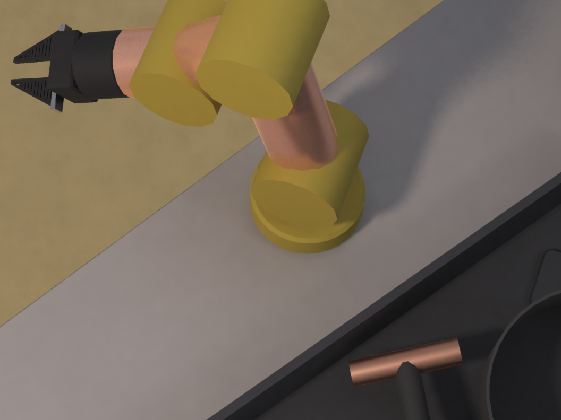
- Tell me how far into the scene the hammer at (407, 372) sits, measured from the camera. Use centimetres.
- The hammer at (407, 372) sits about 153 centimetres away.
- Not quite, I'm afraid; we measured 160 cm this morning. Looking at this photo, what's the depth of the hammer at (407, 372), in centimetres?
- Depth: 160 centimetres.
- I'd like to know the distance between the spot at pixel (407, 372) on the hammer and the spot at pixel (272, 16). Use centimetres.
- I get 40 centimetres.
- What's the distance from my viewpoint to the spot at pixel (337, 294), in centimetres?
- It's 171 centimetres away.
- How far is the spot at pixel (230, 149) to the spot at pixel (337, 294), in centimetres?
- Straight line: 101 centimetres.
